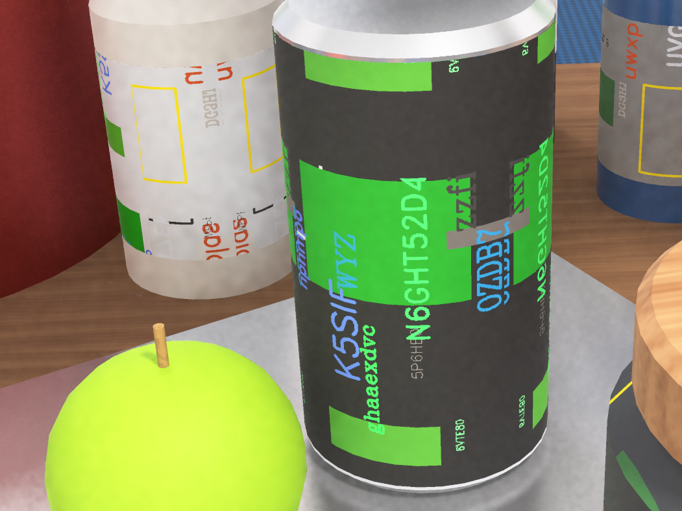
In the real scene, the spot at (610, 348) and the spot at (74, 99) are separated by 202 millimeters, point to point.
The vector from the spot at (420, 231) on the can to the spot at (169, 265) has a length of 168 millimeters.
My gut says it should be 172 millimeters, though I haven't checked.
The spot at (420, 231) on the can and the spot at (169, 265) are 168 millimeters apart.
